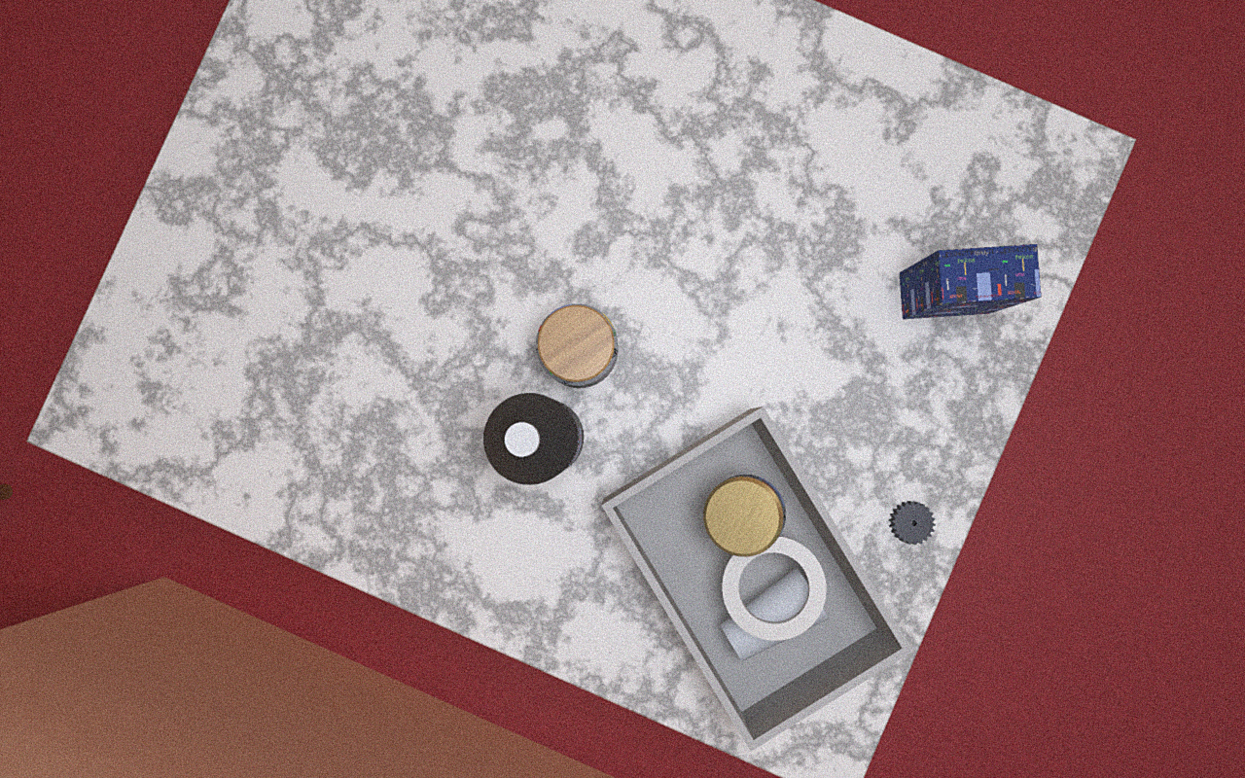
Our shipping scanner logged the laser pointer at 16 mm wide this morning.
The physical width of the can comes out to 87 mm.
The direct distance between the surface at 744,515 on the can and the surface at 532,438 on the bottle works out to 294 mm.
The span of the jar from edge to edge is 87 mm.
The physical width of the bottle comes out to 91 mm.
